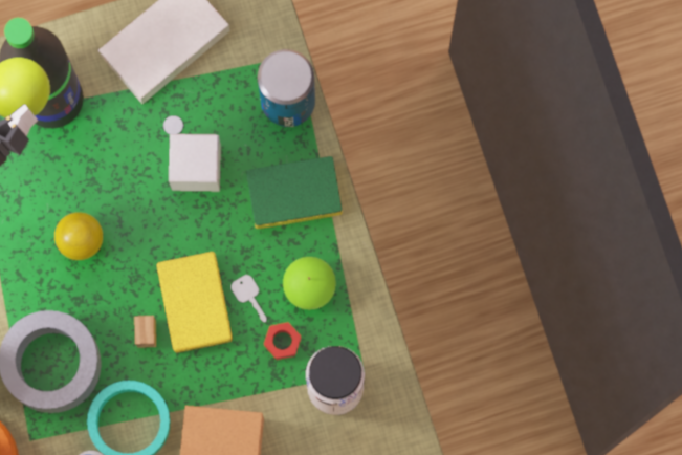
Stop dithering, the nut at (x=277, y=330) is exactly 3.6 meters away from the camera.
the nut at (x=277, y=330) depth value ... 3.6 meters
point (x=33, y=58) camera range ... 3.4 meters
